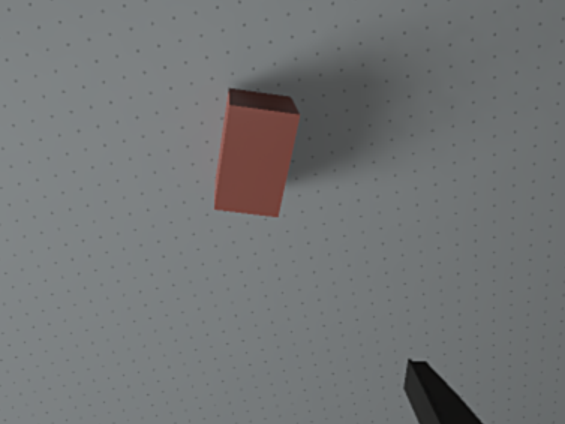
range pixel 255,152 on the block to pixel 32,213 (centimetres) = 11.7
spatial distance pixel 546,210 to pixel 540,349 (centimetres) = 9.2
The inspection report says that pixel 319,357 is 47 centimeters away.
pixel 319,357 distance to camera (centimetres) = 47
